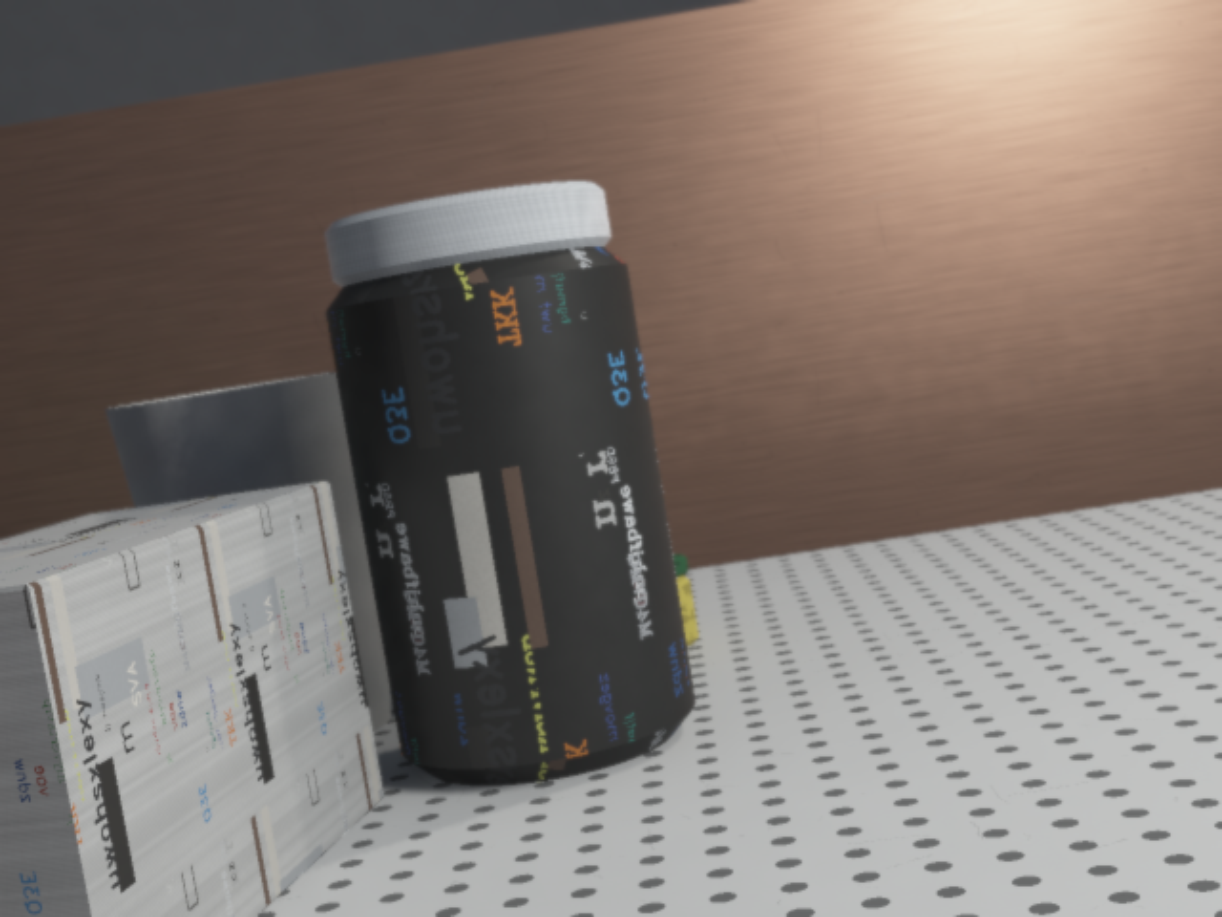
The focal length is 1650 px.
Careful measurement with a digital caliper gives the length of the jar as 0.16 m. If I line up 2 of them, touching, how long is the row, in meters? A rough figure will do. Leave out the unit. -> 0.32
